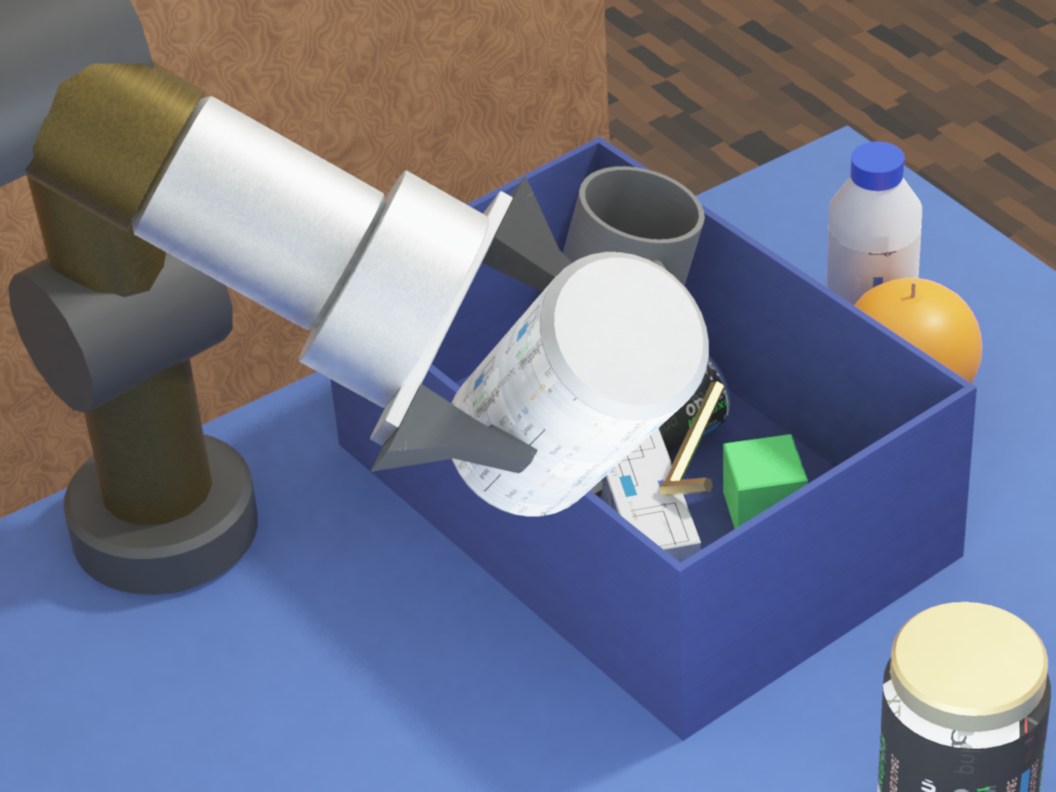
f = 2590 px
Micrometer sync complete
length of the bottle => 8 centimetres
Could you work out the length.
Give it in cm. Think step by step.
Actual size ~ 8.0 cm (given)
Answer: 8.0 cm
